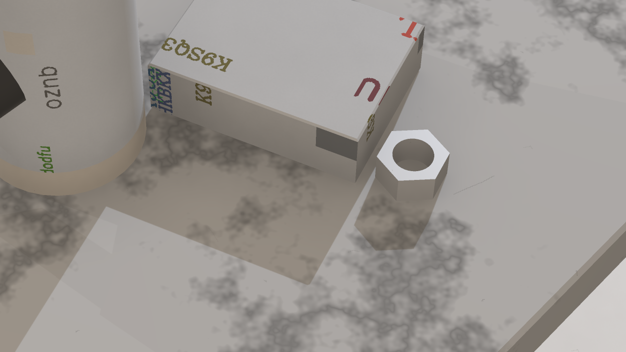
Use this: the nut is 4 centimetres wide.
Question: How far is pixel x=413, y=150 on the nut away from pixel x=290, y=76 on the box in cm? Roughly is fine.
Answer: It comes to 8 centimetres.

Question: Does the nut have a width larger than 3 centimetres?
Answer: Yes

